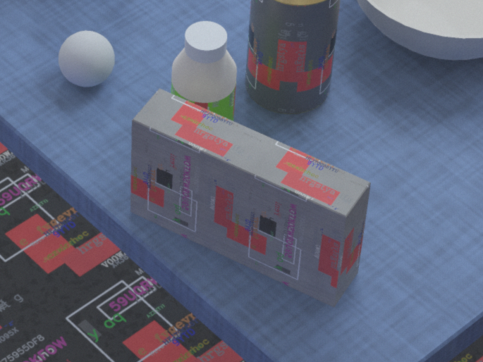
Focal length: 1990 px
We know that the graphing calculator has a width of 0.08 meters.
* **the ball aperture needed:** 0.04 meters
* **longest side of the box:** 0.18 meters
